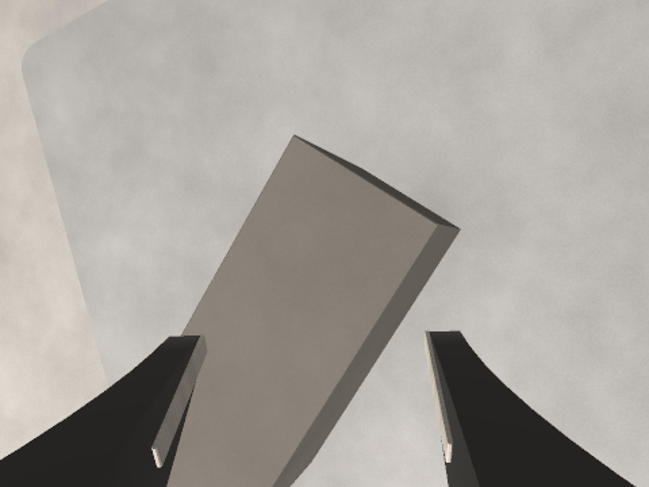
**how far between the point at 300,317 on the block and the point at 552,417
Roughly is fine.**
About 0.13 m

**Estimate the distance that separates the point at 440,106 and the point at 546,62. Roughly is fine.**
About 0.05 m

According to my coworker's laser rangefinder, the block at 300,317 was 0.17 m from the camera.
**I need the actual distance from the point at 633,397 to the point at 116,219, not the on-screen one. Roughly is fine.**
About 0.27 m

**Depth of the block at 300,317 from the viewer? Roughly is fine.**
0.17 m

